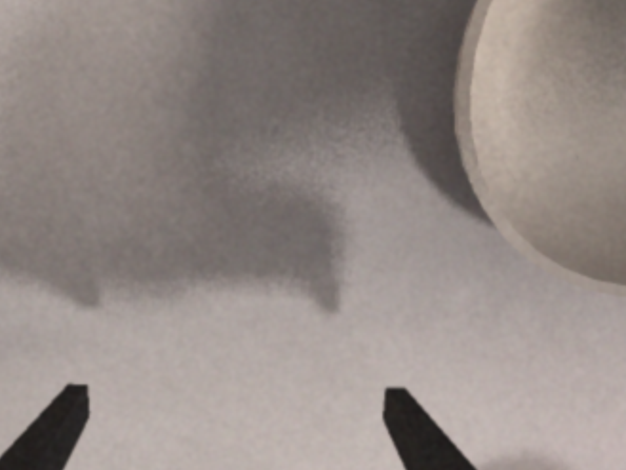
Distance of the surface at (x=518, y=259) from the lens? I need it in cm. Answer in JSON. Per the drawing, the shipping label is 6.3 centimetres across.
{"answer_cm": 16.3}

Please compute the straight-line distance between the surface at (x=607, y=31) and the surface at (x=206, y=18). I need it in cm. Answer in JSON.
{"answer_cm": 11.2}

